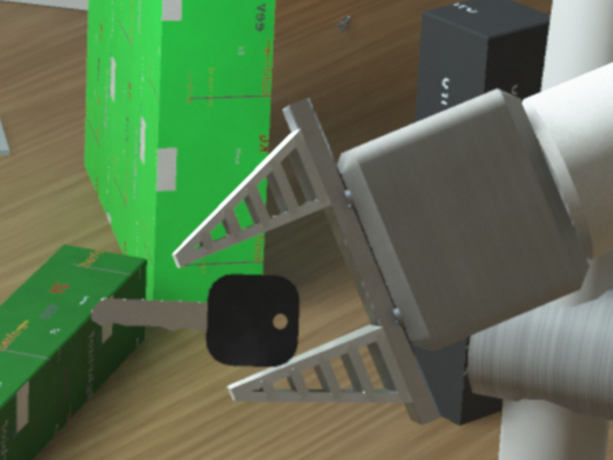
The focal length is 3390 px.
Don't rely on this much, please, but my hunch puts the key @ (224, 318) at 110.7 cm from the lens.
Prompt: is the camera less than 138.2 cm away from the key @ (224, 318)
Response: Yes

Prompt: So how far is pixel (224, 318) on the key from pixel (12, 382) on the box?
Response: 54.1 cm

